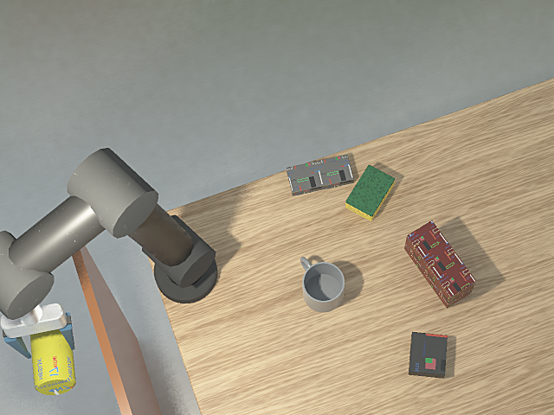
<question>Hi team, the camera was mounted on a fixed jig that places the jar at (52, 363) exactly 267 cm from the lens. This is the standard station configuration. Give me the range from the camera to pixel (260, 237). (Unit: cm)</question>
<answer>312</answer>
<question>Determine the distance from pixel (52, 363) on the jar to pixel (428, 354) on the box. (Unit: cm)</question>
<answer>93</answer>
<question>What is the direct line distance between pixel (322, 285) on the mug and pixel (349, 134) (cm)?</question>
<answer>142</answer>
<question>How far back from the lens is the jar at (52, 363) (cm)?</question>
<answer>267</answer>
